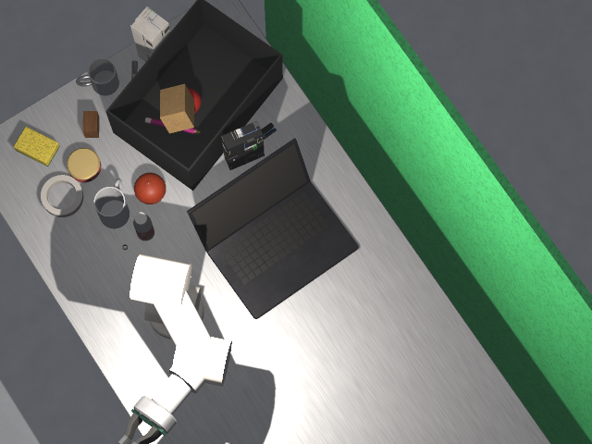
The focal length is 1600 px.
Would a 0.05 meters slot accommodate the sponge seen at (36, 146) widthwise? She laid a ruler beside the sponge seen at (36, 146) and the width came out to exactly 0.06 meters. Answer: No.
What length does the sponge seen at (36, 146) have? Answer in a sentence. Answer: It's 0.1 meters long.
